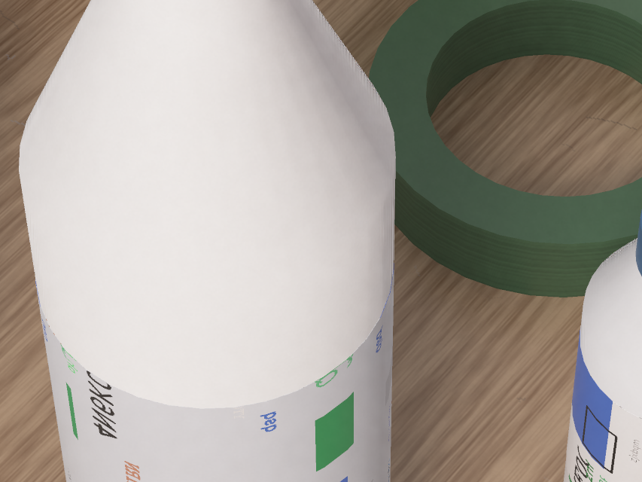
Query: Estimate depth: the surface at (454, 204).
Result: 73.1cm
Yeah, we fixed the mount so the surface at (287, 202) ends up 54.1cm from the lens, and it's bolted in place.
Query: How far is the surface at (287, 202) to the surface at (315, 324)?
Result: 3.6cm
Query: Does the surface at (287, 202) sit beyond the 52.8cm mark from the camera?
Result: yes
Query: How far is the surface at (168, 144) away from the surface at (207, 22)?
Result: 2.8cm
